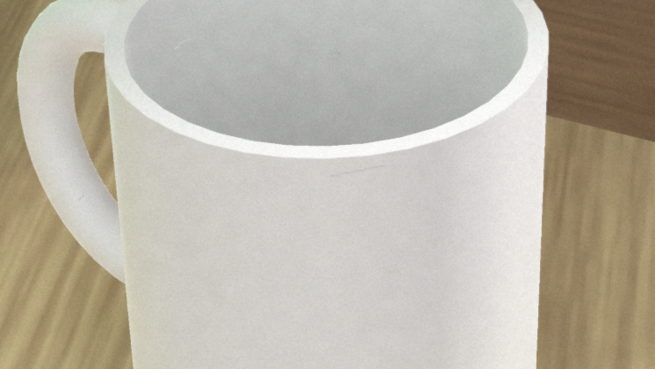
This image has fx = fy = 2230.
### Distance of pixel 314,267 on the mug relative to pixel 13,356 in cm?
10.4

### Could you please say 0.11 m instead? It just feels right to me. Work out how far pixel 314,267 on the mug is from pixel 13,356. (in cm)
10.4

